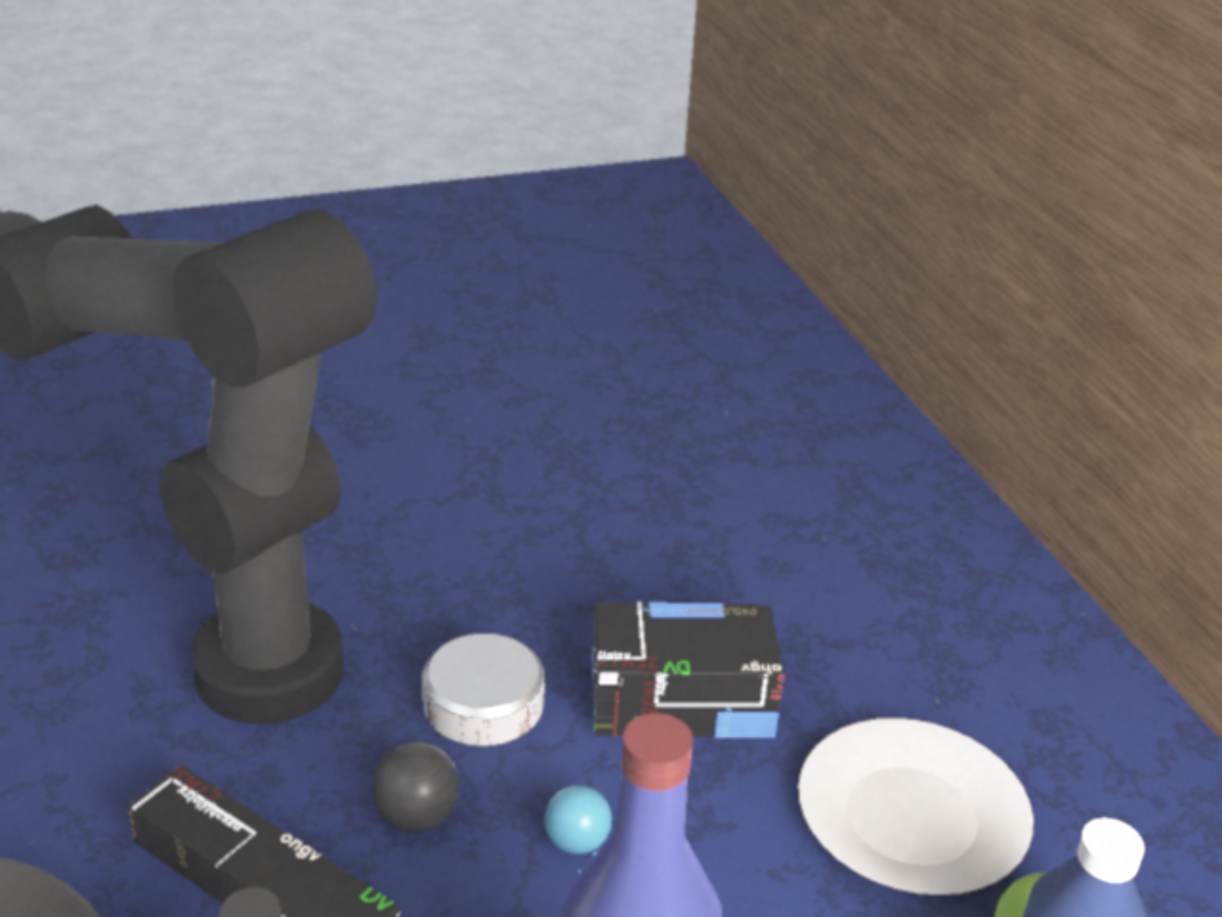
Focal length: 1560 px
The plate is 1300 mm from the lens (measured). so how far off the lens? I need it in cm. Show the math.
Depth = 130.0 cm (from the question)
Answer: 130.0 cm
